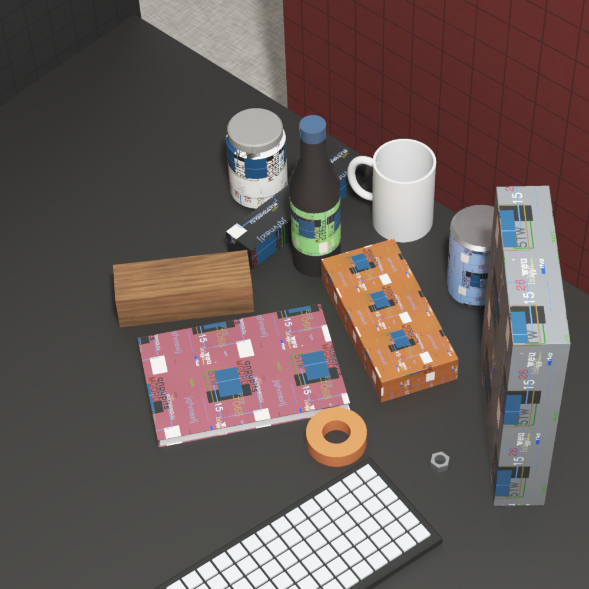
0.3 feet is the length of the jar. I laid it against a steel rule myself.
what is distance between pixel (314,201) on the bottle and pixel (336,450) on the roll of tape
Straight line: 0.7 feet.
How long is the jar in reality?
The answer is 0.3 feet.
